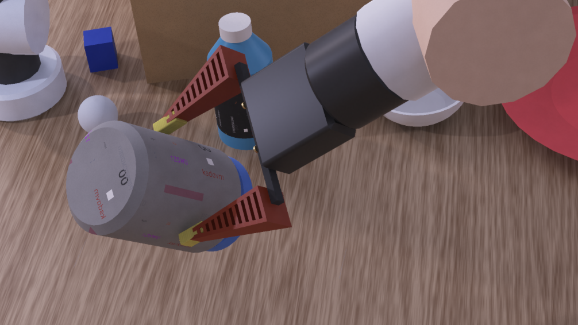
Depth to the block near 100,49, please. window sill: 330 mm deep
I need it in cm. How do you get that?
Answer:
Actual span: about 3.1 cm
Endpoints: (86, 51), (115, 47)
Span in pixels = sqrt((115 - 86)^2 + (51 - 47)^2) = 29 px
Focal length: about 1260 px
Distance from the camera = focal length * actual span / span in pixels = 1260 * 3.1 / 29 = 134.7 cm
